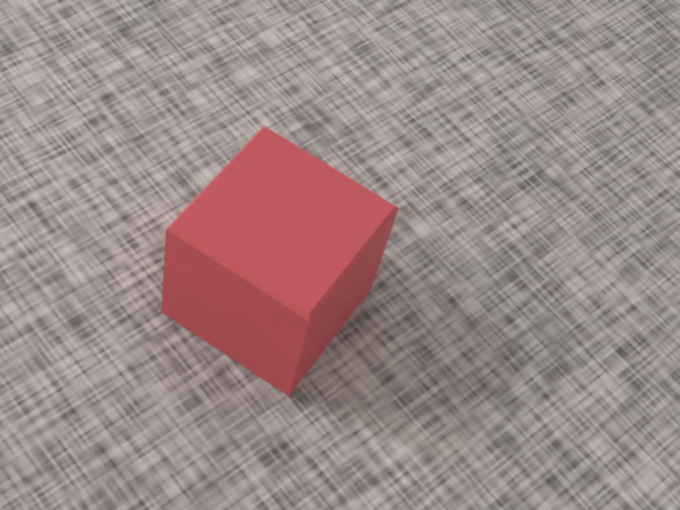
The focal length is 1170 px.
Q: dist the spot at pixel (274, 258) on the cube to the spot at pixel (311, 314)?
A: roughly 2.4 centimeters
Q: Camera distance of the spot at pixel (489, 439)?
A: It's 43.3 centimeters away.
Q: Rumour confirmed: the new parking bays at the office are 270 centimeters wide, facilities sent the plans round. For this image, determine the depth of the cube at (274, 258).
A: Somewhere near 39.3 centimeters.
